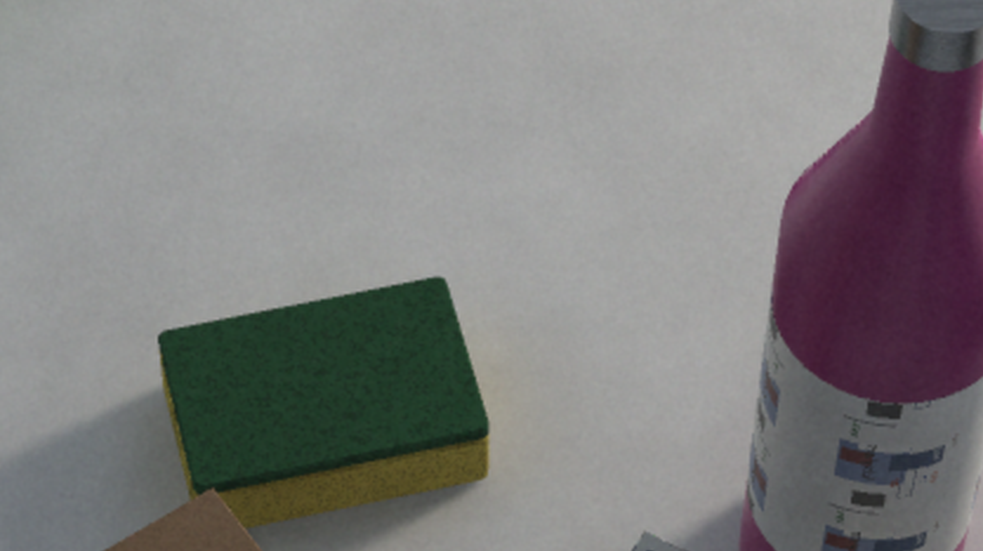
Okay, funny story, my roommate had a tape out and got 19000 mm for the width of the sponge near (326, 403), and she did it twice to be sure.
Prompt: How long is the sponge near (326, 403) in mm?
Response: ~106 mm

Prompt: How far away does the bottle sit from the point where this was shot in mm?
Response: ~1101 mm

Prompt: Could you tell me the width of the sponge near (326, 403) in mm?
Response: It looks closer to 73 mm, so I'd double-check that 19000 mm.

